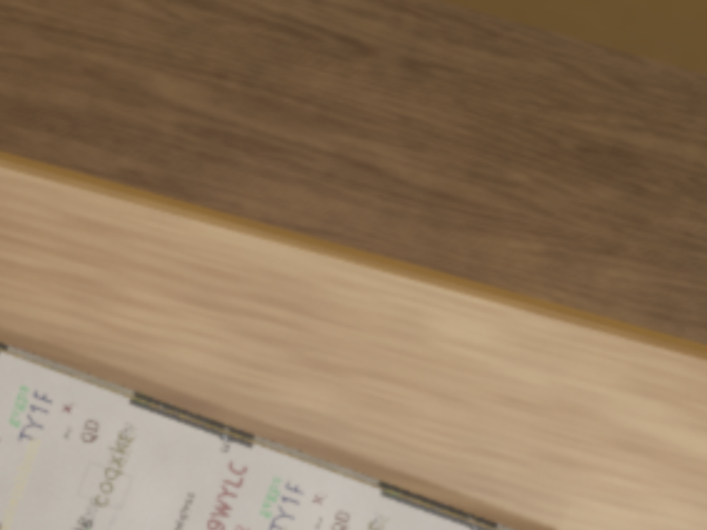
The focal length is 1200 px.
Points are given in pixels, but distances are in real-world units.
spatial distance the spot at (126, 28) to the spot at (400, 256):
0.36m
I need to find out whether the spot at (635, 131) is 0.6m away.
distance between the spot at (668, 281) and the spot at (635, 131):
0.16m
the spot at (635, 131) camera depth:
1.24m
